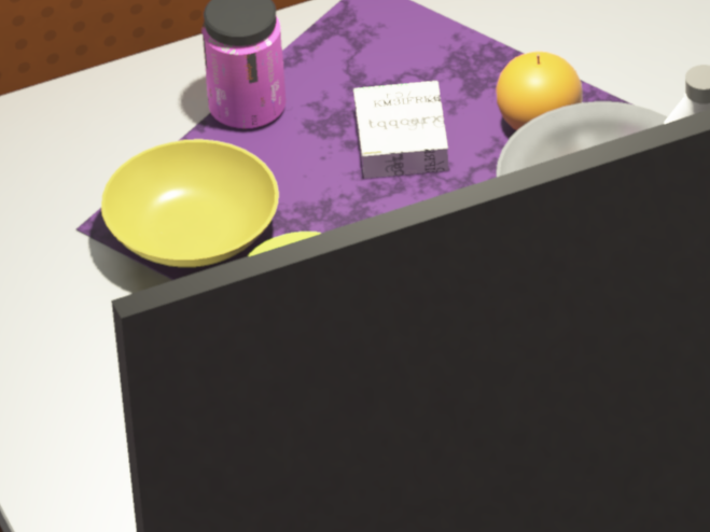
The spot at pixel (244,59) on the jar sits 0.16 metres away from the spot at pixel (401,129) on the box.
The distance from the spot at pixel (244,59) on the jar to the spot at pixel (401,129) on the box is 0.16 metres.
